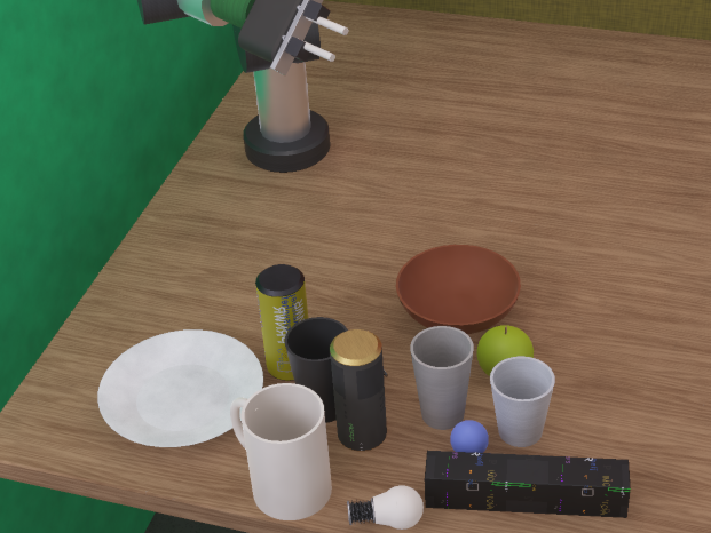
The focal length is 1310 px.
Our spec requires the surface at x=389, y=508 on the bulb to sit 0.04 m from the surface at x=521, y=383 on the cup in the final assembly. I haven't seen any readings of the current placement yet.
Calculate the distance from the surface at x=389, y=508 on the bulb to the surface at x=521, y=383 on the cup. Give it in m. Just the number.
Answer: 0.21
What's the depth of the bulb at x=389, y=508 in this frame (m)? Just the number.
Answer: 1.28
